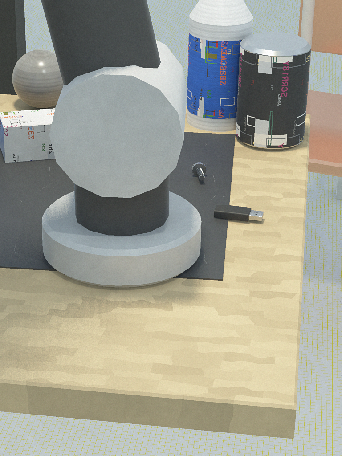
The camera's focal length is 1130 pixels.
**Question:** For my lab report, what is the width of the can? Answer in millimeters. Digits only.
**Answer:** 73

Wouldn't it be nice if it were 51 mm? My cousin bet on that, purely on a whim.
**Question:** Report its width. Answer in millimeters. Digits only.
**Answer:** 73

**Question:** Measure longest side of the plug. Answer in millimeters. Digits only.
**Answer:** 45

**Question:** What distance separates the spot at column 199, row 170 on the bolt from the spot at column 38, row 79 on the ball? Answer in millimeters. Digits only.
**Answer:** 248

